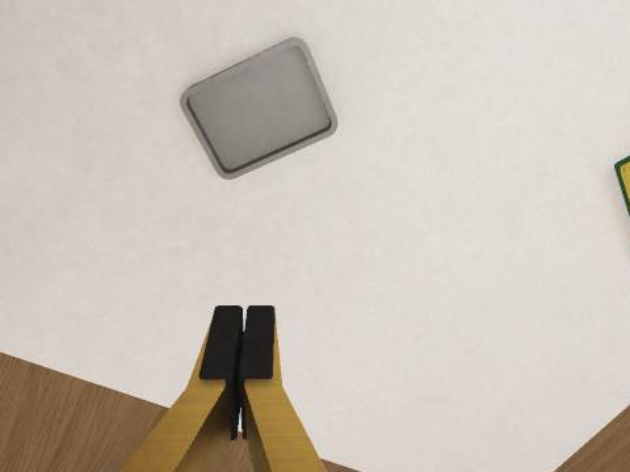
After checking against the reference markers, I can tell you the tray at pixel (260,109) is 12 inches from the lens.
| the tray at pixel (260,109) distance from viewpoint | 12 inches |
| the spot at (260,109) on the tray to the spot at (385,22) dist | 3.7 inches |
